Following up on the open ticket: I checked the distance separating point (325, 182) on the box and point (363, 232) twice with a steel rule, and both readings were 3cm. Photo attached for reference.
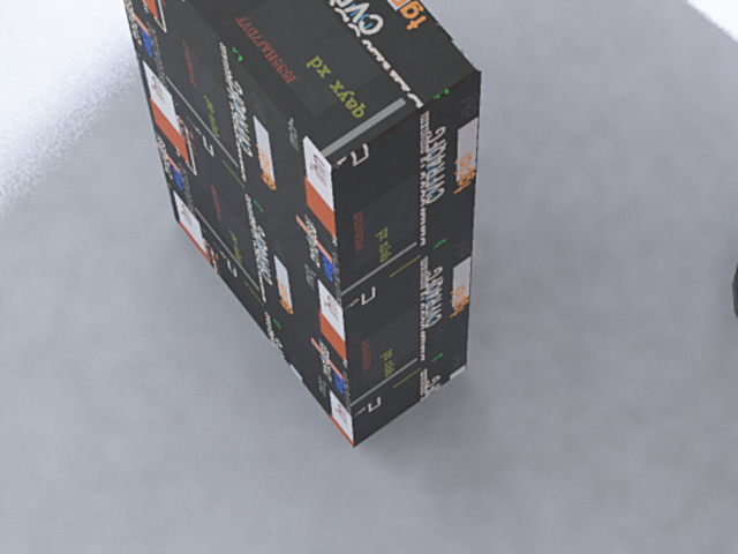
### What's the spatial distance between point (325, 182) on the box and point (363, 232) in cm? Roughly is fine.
3cm.

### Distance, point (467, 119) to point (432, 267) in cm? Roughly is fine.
Approximately 6cm.

